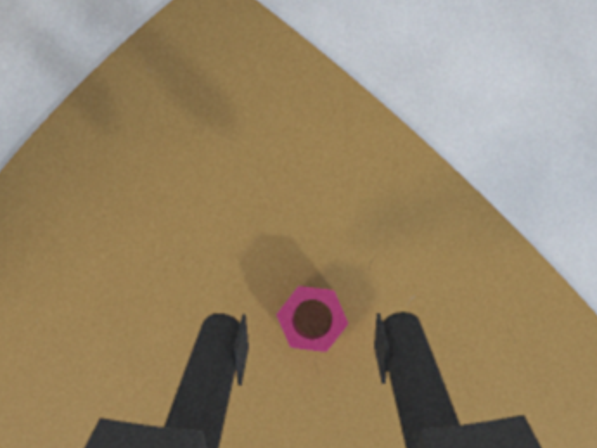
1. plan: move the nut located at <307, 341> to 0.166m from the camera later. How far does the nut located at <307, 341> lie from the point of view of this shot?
Close to 0.17m.
